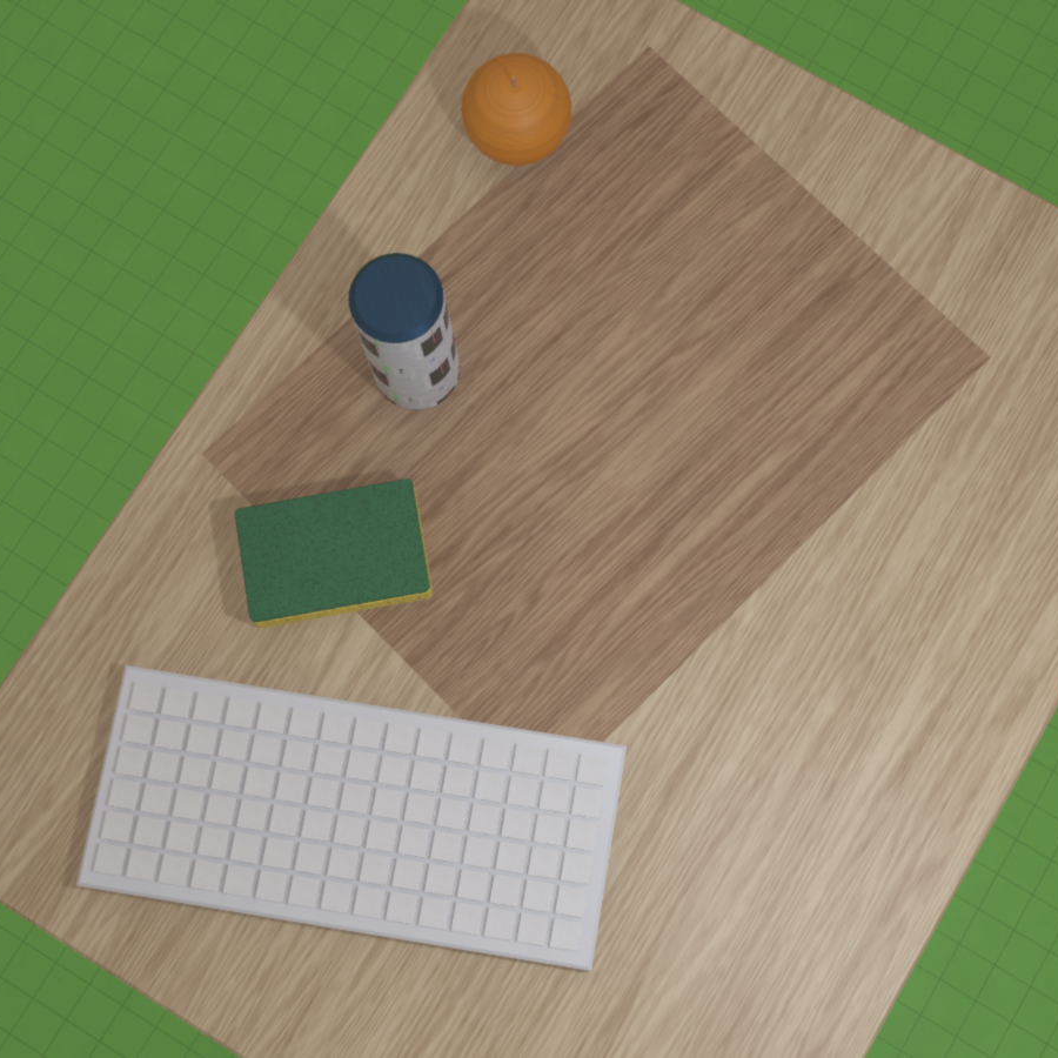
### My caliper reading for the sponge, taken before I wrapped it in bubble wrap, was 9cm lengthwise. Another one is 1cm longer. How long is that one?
10cm

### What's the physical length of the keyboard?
24.9cm

